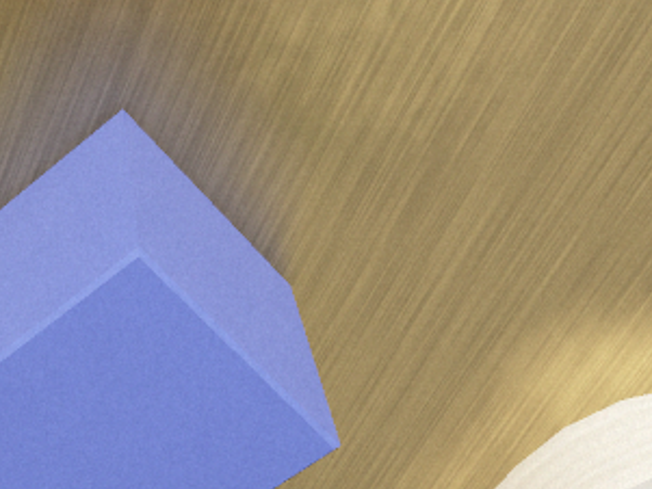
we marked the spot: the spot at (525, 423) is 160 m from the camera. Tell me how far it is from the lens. It looks closer to 165 mm, so I'd double-check that 160 m.
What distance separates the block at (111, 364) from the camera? 109 mm.
